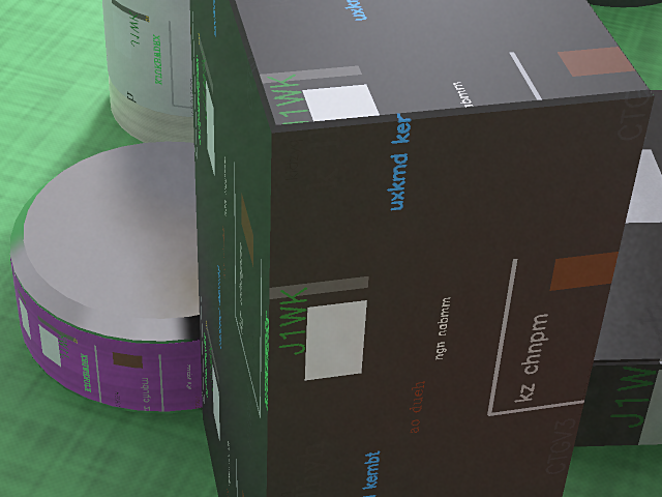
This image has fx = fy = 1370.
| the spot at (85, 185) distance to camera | 38.9 cm |
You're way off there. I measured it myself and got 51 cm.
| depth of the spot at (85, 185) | 51 cm |
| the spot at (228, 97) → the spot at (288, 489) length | 9.5 cm |
